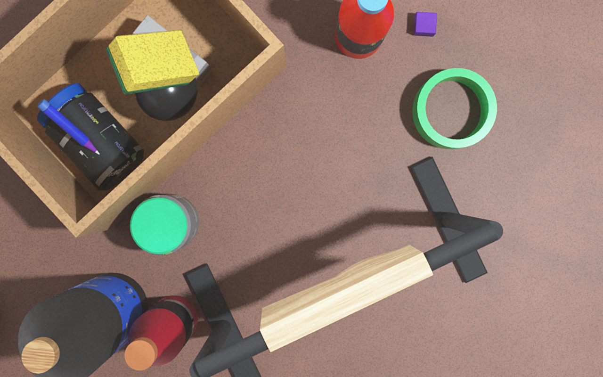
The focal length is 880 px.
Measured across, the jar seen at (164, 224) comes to 7 cm.
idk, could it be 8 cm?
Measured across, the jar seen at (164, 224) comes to 7 cm.
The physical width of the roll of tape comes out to 10 cm.
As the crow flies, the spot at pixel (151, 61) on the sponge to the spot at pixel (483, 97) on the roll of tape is 41 cm.
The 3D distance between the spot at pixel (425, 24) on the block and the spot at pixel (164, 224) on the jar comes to 40 cm.
